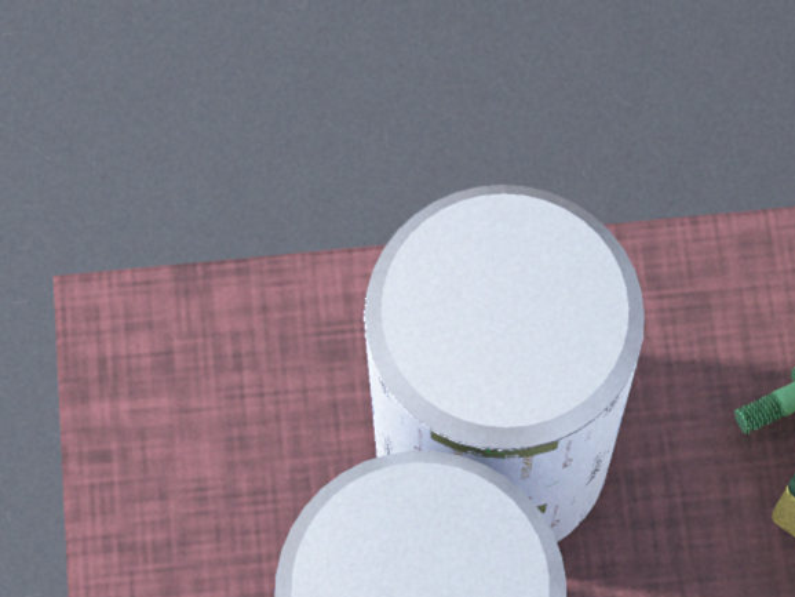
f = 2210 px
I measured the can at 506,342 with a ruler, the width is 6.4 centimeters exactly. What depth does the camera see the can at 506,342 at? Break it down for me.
Actual size = 6.4 cm (your figure)
Edges: (364, 314), (629, 387)
Apparent size = √((629 - 364)² + (387 - 314)²) = 275 px
Depth = focal length · actual size / apparent size = 2210 · 6.4 / 275 = 51.4 cm
